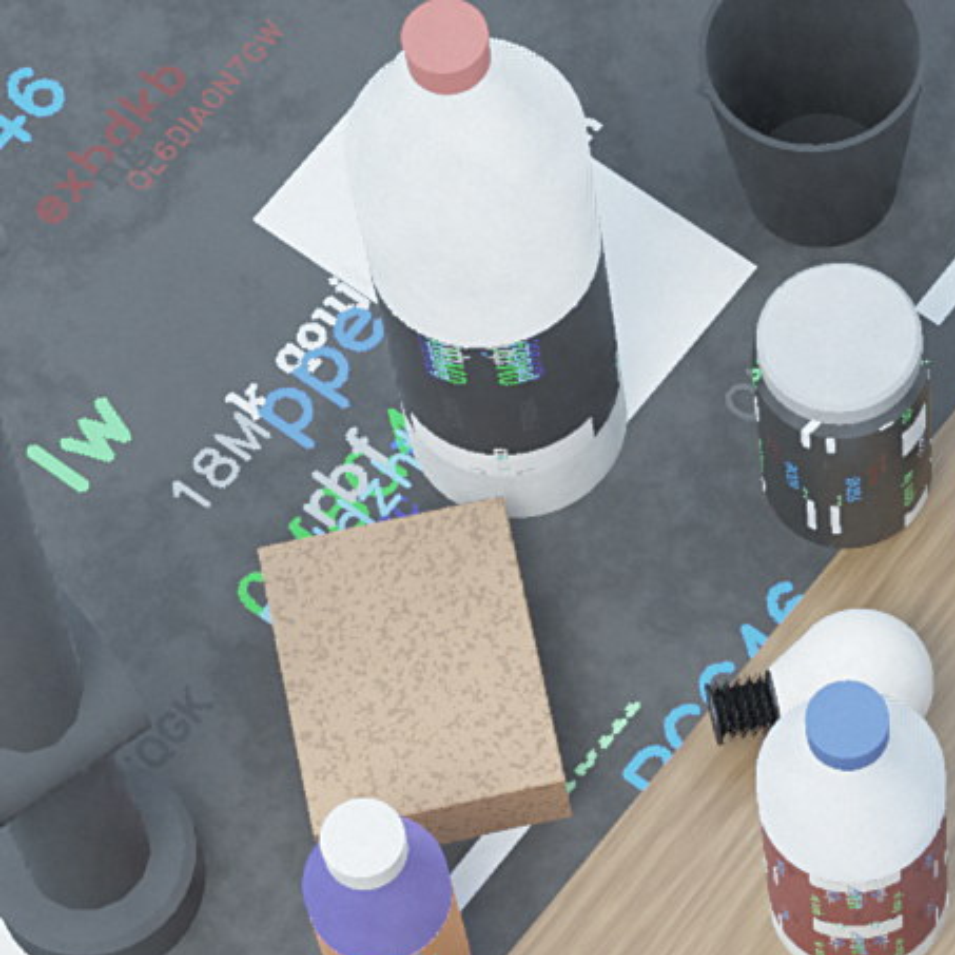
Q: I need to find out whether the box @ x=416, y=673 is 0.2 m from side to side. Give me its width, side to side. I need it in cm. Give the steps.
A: Depth ≈ 202.4 cm
Edge pixels: (289, 709), (536, 656)
Size in pixels = sqrt((536 - 289)^2 + (709 - 656)^2) = 253 px
Focal length ≈ 5270 px
Actual size = depth * size in pixels / focal length = 202.4 * 253 / 5270 = 9.7 cm
